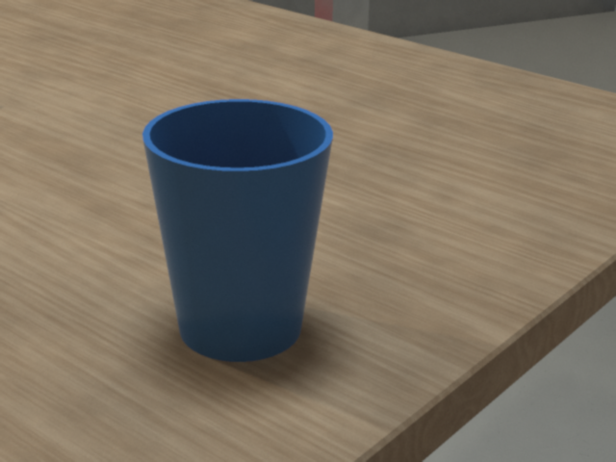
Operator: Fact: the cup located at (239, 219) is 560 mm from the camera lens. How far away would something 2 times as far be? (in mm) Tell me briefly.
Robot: That would be 1120 mm.
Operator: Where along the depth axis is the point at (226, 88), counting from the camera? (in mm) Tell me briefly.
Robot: 1021 mm from the camera.
